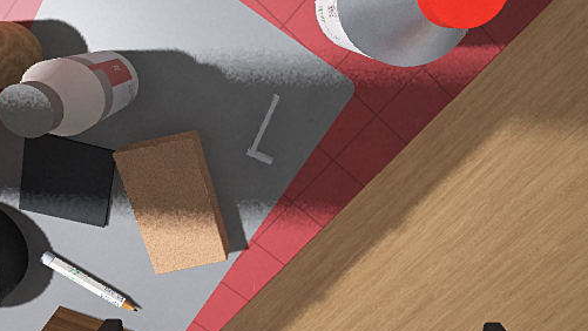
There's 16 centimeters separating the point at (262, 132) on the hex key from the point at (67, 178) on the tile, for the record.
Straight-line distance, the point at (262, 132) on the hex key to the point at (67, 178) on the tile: 16 centimeters.
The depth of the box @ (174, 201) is 34 centimeters.
